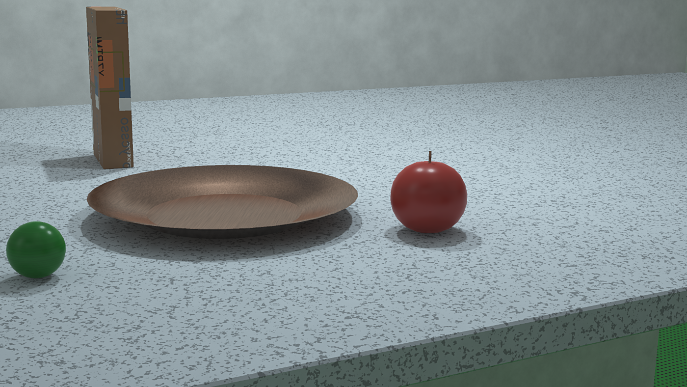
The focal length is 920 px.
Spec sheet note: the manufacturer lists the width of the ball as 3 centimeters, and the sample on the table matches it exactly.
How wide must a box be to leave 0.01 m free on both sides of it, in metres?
0.05
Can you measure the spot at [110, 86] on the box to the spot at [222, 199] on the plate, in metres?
0.166
